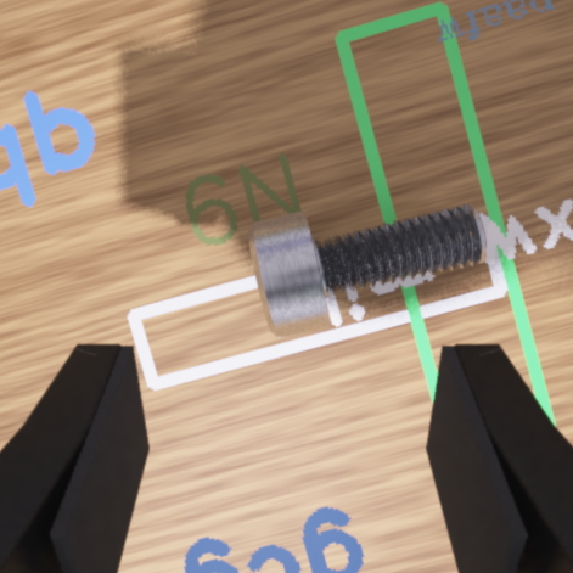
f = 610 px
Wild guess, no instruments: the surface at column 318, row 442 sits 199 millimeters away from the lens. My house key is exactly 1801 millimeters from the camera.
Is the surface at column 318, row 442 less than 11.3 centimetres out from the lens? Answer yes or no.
No

